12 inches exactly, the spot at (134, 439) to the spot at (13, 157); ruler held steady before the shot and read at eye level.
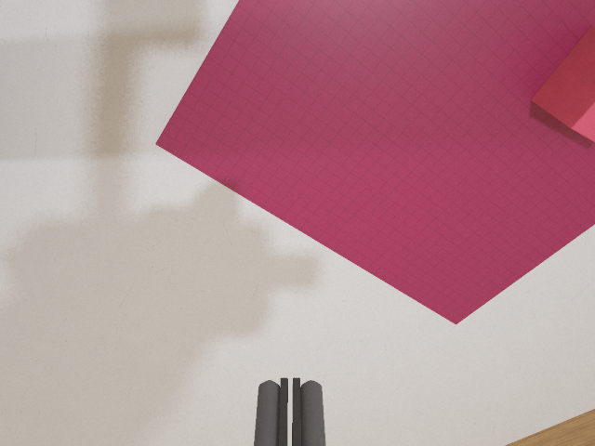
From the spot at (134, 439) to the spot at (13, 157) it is 12 inches.
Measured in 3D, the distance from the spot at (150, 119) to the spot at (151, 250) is 3.6 inches.
